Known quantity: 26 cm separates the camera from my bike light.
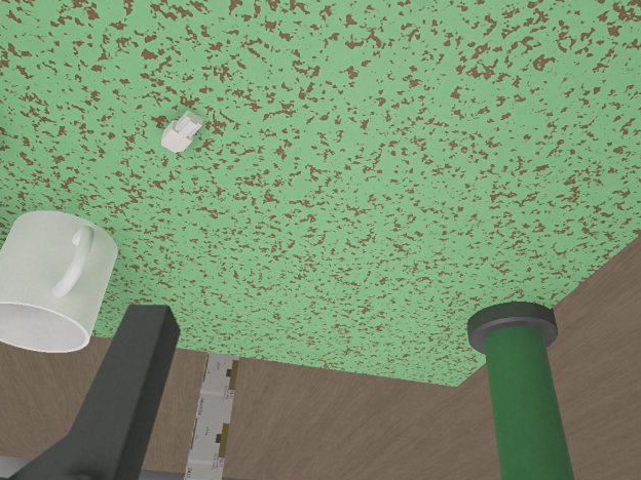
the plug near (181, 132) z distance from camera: 36.9 cm.
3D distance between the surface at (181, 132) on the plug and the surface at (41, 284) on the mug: 16.6 cm.
